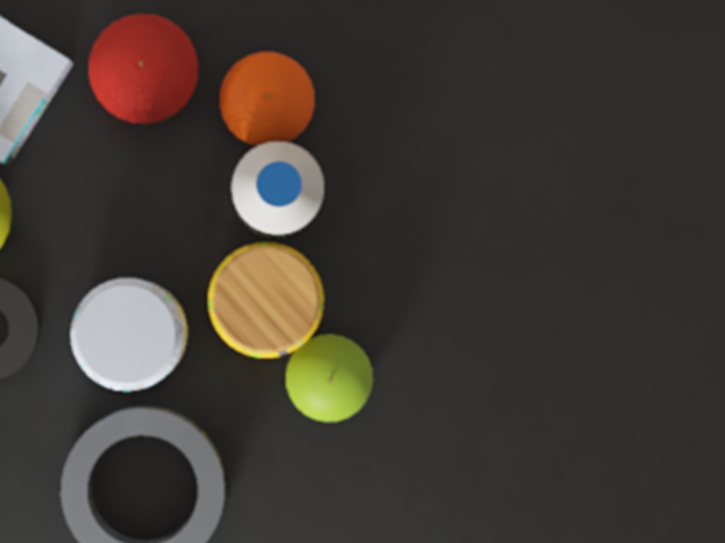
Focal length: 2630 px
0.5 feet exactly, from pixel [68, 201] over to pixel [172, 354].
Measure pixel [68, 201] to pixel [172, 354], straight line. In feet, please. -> 0.5 feet
